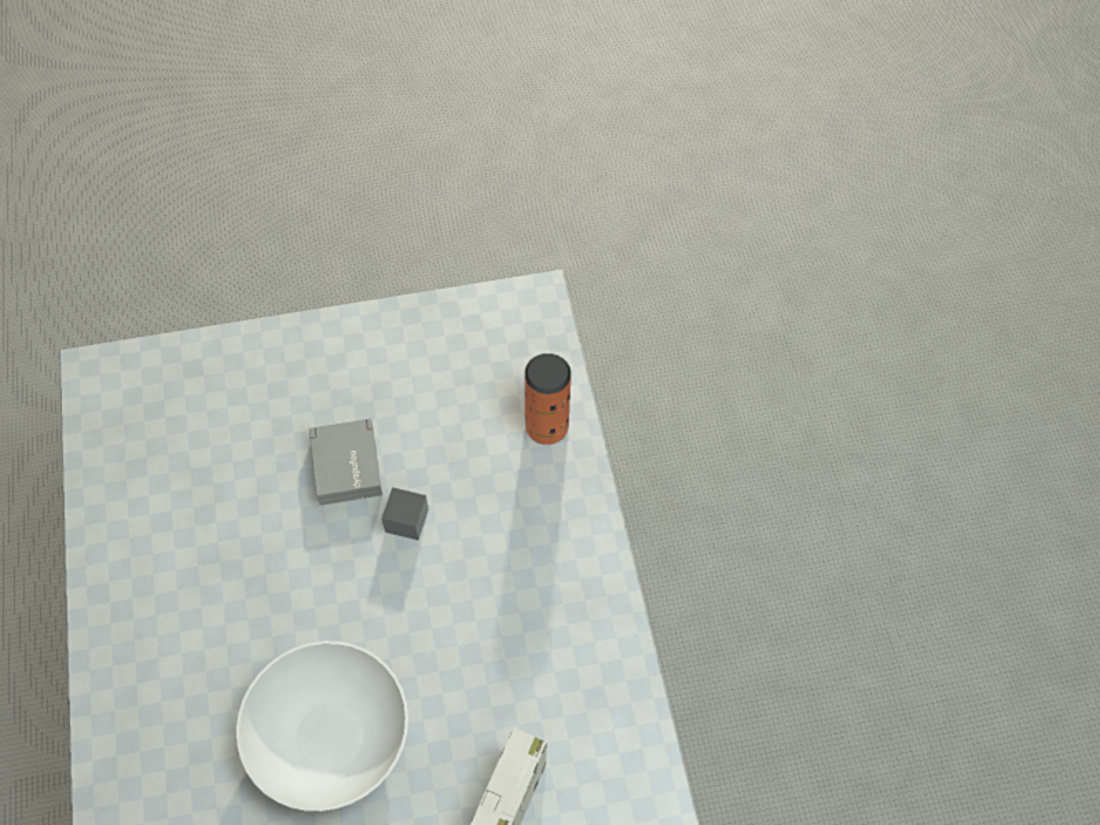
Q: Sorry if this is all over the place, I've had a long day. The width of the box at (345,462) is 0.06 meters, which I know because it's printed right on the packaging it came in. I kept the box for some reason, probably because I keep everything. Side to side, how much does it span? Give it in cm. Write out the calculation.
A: Real size ≈ 6.0 cm, as given
There's nothing to calculate: the width is 6.0 cm.
